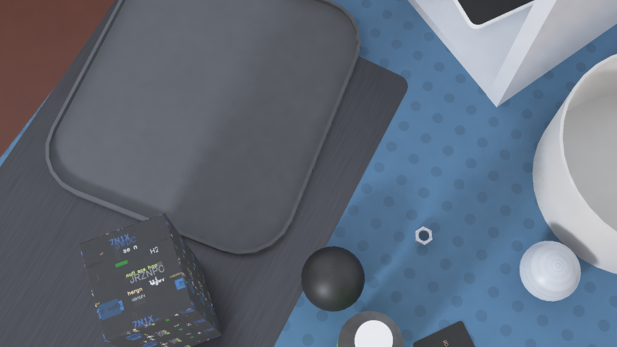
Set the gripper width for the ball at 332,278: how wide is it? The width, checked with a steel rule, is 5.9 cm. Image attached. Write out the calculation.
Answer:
Real size = 5.9 cm (as stated)
Answer: 5.9 cm
